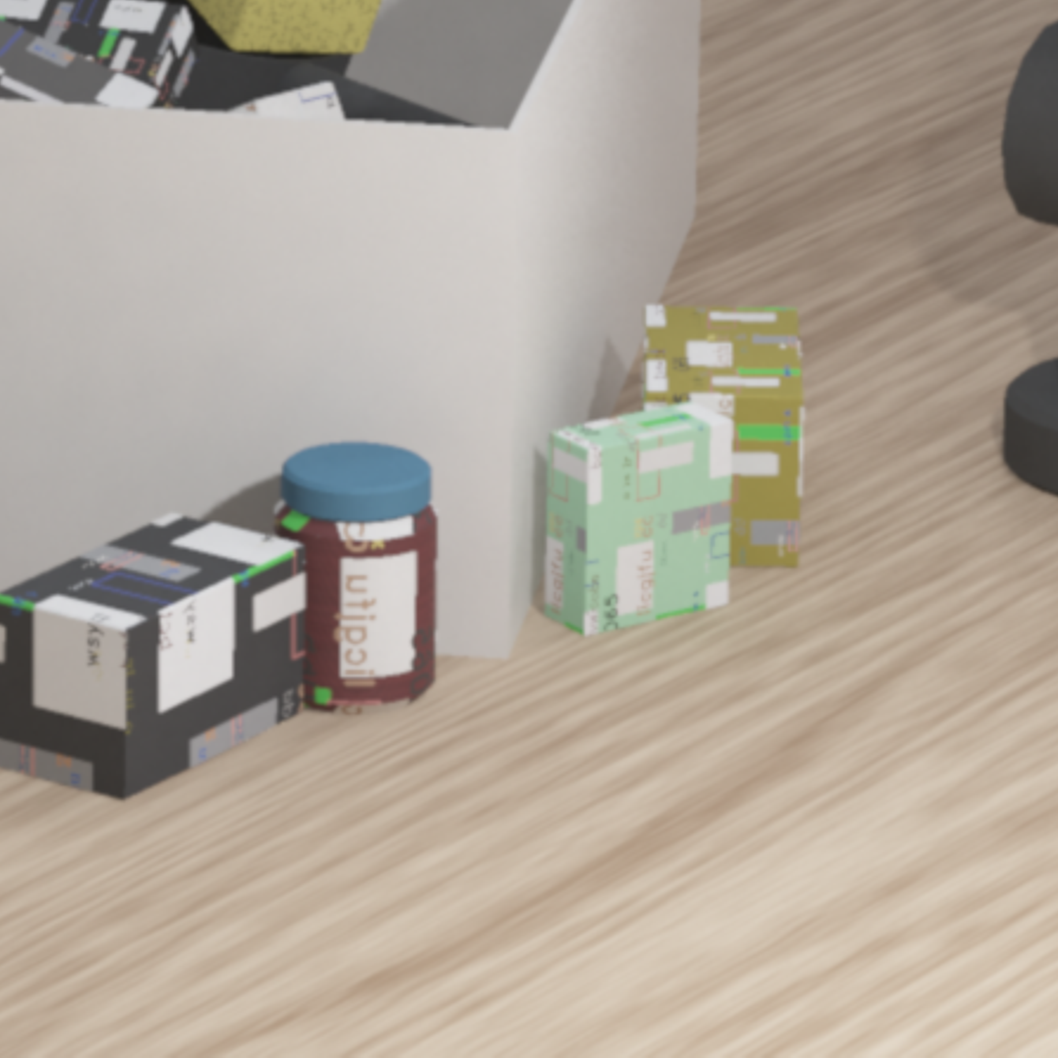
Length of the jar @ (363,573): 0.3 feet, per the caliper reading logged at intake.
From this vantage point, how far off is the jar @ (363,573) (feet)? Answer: 10.2 feet
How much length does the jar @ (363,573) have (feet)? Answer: 0.3 feet
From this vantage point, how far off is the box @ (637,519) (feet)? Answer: 10.5 feet
